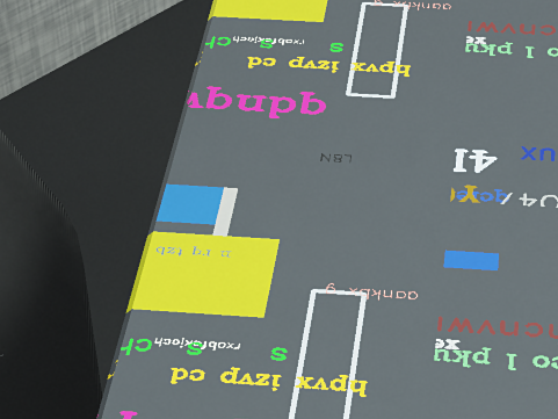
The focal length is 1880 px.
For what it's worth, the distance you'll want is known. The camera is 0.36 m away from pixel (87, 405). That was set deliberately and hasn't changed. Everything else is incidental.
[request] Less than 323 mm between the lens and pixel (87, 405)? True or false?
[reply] False
